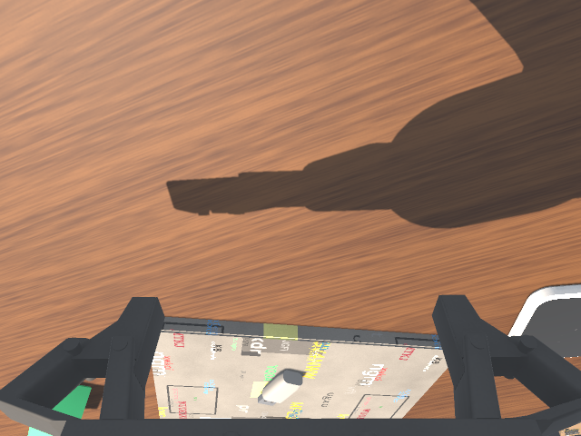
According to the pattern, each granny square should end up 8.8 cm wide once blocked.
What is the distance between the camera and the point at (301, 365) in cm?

It's about 26.4 cm away.

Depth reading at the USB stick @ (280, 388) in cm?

It's 26.4 cm away.

